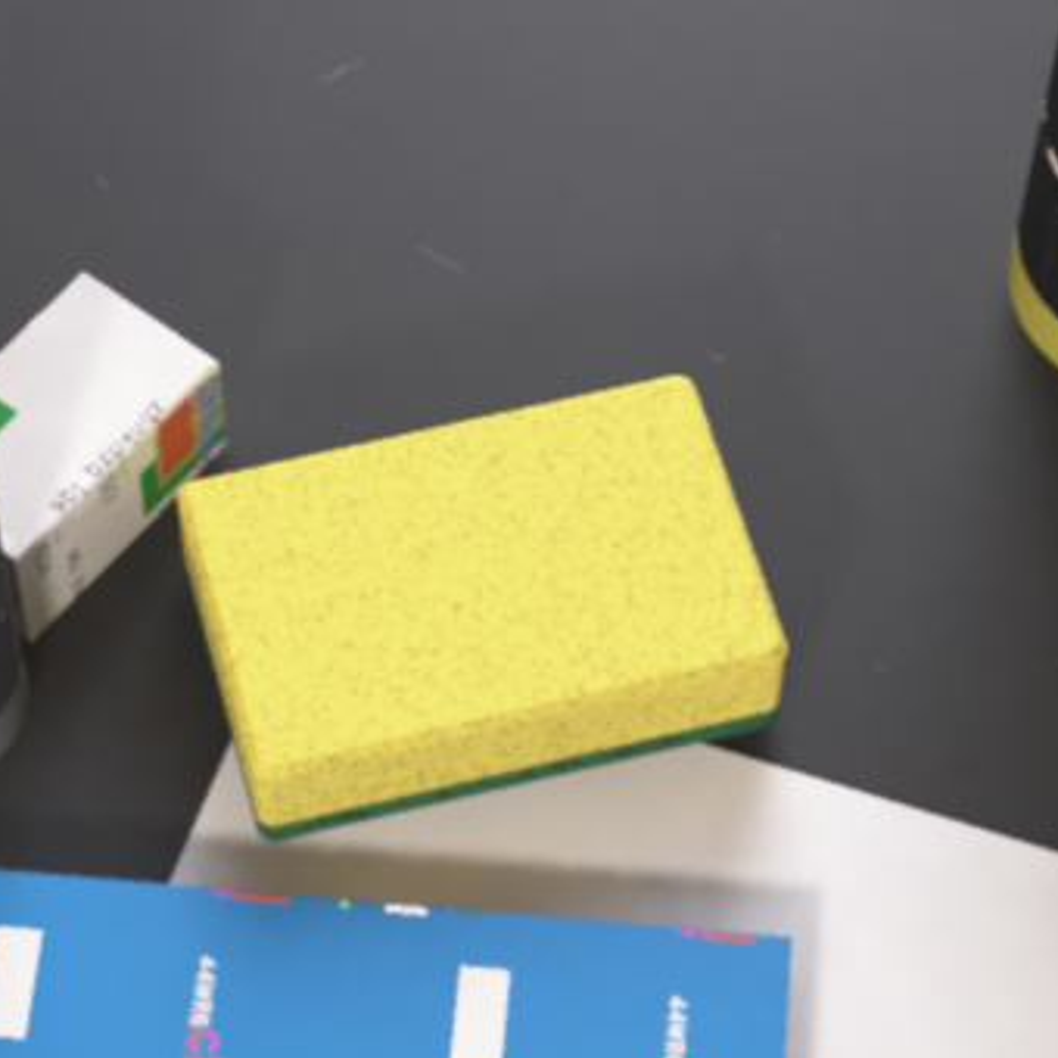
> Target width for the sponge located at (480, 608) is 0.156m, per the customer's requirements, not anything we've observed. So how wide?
~0.078m
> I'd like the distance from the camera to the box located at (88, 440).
~0.801m
